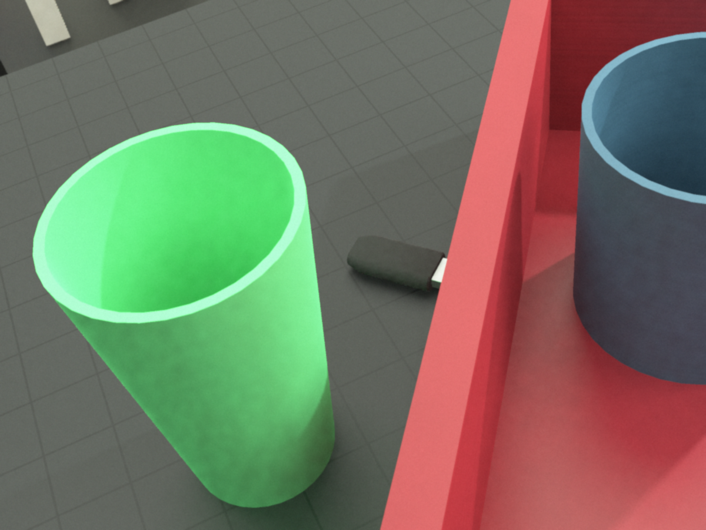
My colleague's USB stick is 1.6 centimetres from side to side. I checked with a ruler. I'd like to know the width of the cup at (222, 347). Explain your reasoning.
Depth ≈ 24.2 cm
Endpoints: (123, 384), (311, 233)
Size in pixels = √((311 − 123)² + (384 − 233)²) = 241 px
Focal length ≈ 910 px
Actual size = depth × size in pixels / focal length = 24.2 × 241 / 910 = 6.4 cm
